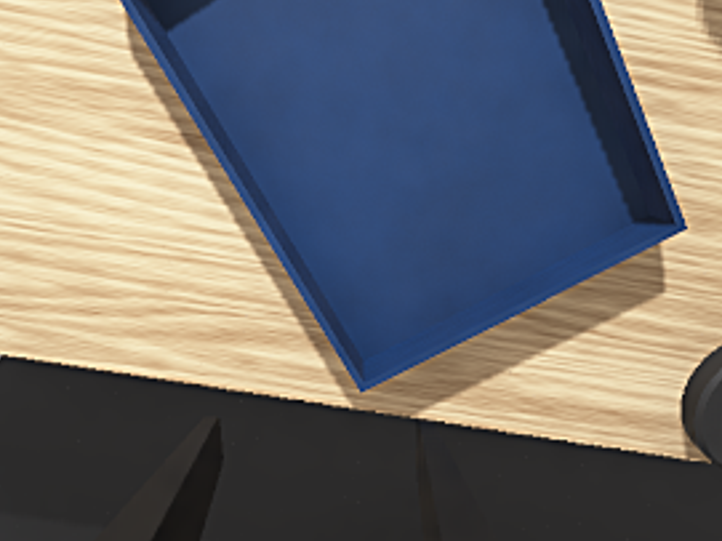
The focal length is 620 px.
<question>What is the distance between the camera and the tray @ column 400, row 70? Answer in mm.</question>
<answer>330 millimetres</answer>
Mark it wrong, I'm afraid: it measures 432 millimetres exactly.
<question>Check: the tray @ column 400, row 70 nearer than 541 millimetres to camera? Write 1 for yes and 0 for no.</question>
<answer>1</answer>
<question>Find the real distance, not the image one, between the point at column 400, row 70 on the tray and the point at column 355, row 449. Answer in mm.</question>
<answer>949 millimetres</answer>
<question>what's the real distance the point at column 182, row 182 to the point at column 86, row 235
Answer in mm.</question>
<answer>84 millimetres</answer>
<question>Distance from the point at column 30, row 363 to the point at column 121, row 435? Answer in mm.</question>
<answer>361 millimetres</answer>
